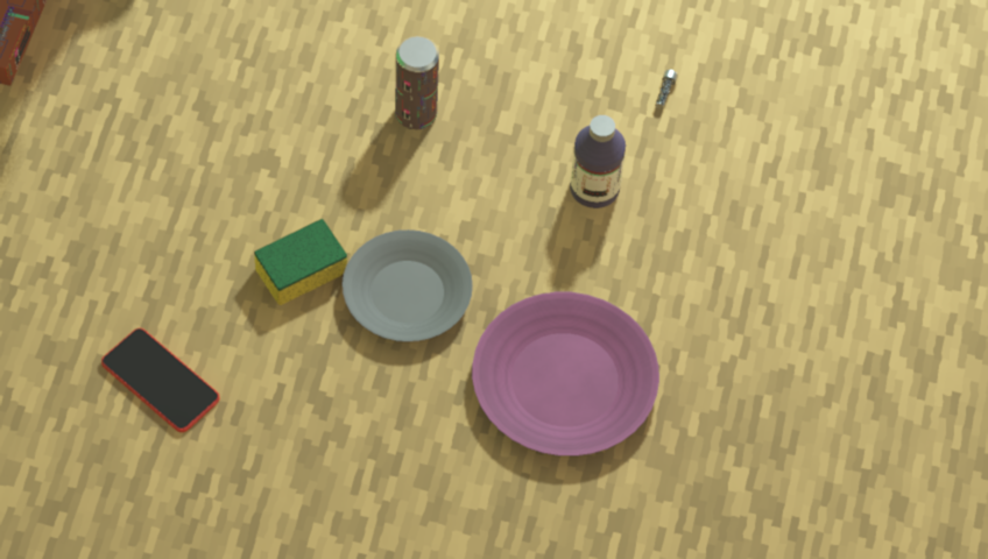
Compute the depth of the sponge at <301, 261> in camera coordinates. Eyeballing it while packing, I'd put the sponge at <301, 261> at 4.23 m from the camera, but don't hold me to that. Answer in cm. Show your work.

Physical size ≈ 7.2 cm
Edge pixels: (287, 234), (314, 288)
Apparent size = sqrt((314 - 287)^2 + (288 - 234)^2) = 60 px
Focal length ≈ 2780 px
Distance = focal length * physical size / apparent size = 2780 * 7.2 / 60 = 333.6 cm
